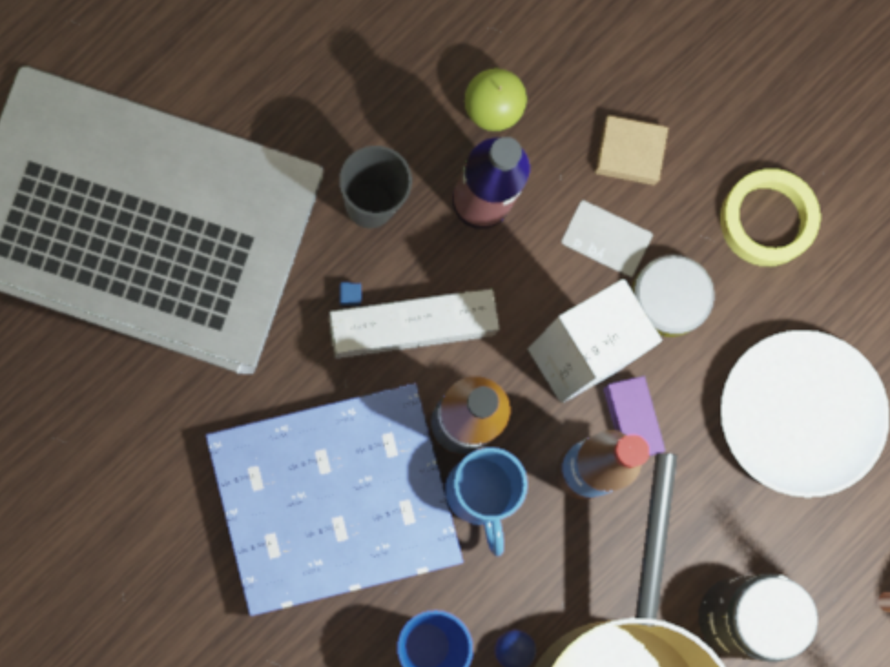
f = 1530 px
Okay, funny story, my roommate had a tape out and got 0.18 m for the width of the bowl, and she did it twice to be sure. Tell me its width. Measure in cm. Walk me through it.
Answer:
True span = 18.0 cm (your figure)
Answer: 18.0 cm
